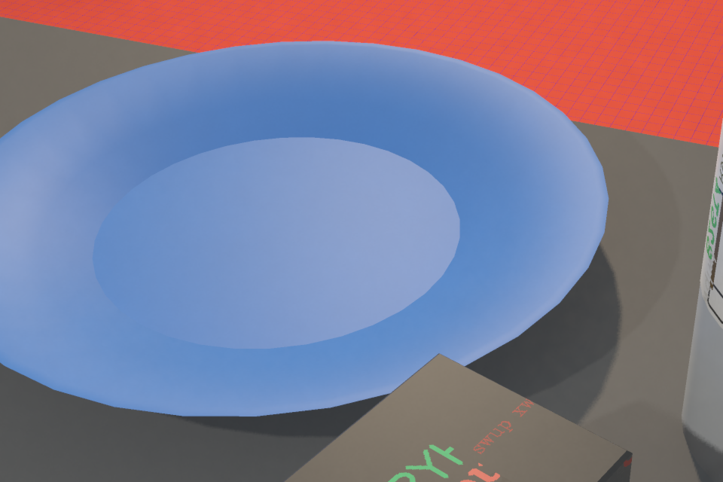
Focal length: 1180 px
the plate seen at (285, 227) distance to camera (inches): 13.5
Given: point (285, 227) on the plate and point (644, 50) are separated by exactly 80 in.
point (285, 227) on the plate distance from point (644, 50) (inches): 80
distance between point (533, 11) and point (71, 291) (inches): 87.1
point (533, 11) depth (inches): 95.8
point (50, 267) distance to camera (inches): 12.8
